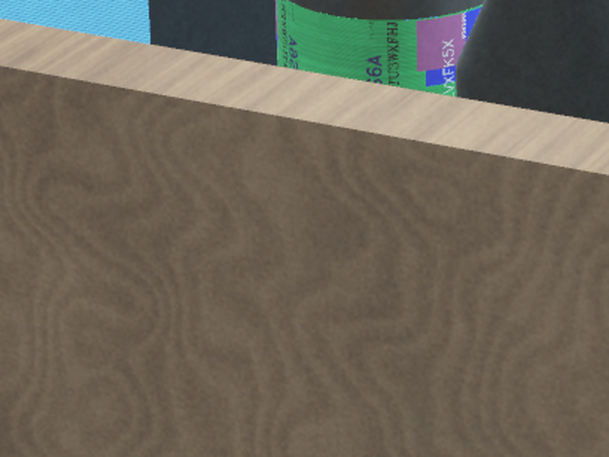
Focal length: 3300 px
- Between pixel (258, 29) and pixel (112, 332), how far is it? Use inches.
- That's roughly 79.7 in.
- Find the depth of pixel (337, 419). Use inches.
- Around 23.1 in.
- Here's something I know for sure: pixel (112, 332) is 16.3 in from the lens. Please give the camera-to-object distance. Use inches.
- It's 16.3 in away.
